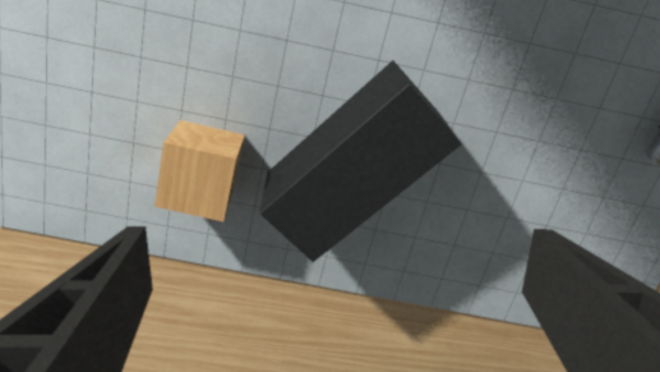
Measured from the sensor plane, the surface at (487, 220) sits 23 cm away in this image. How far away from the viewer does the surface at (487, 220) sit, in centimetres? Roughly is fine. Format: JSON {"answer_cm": 23}
